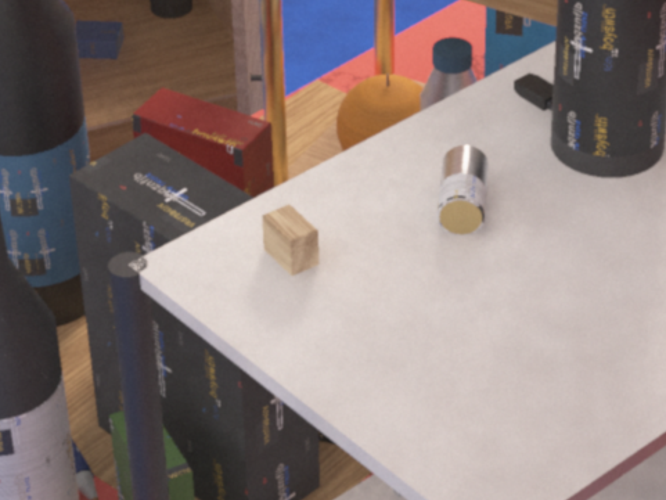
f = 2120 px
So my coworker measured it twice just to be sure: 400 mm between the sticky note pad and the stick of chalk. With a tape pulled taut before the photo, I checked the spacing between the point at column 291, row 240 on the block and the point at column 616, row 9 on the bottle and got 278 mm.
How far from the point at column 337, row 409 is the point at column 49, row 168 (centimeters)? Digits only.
61.2
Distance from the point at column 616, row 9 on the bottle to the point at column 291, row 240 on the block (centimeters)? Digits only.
27.8
